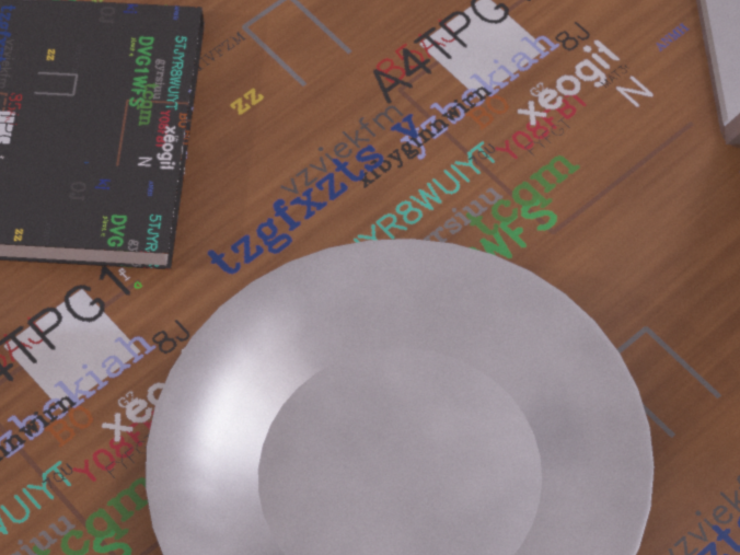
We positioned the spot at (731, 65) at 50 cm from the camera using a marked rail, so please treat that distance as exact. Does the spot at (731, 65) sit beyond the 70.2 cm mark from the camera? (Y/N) N
